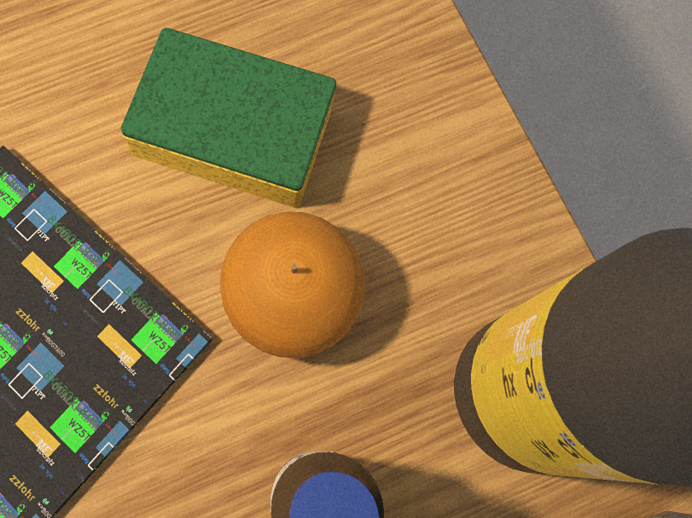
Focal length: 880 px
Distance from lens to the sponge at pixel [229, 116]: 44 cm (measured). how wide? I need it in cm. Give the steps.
Depth = 44.0 cm (as stated)
Endpoints: (137, 86), (319, 144)
Size in pixels = √((319 - 137)² + (144 - 86)²) = 191 px
Actual size = depth · size in pixels / focal length = 44.0 · 191 / 880 = 9.6 cm
